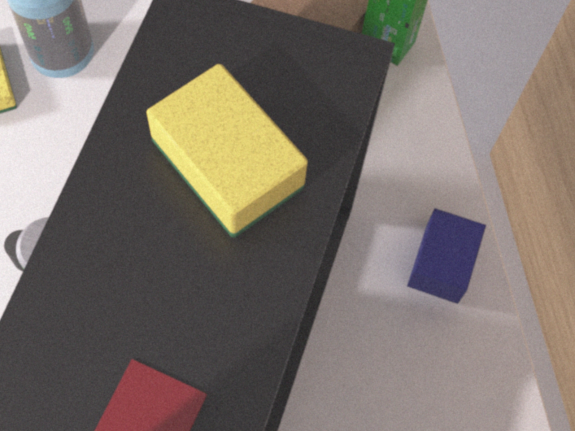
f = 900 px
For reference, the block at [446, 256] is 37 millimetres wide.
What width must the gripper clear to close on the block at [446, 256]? 37 millimetres
